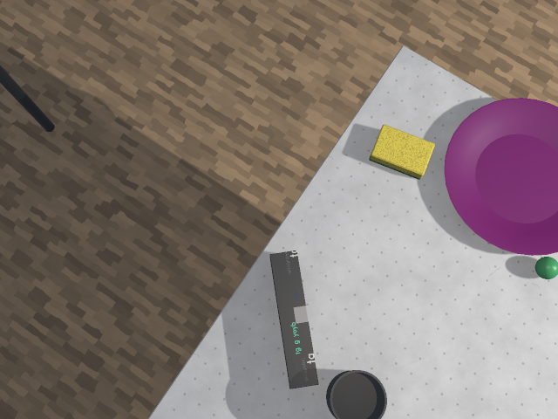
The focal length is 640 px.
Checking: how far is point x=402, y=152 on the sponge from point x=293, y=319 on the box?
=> 12.7 inches
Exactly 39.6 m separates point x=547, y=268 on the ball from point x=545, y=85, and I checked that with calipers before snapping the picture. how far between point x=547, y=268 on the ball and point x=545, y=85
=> 39.6 m can't be right. It looks like about 39.6 inches.
